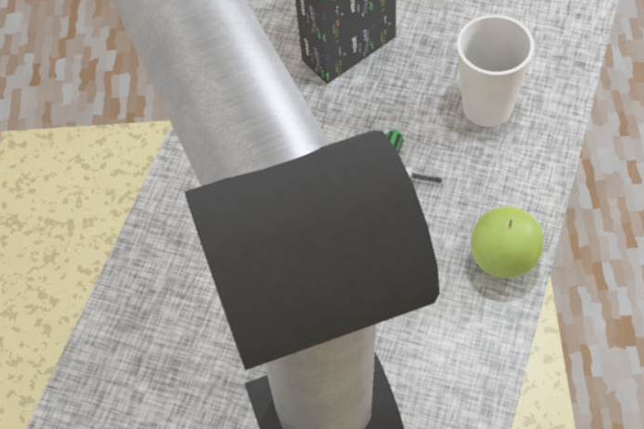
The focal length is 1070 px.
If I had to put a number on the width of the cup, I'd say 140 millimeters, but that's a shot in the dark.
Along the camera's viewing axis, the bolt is 978 millimeters out.
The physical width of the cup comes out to 59 millimeters.
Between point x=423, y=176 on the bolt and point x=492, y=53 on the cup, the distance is 134 millimeters.
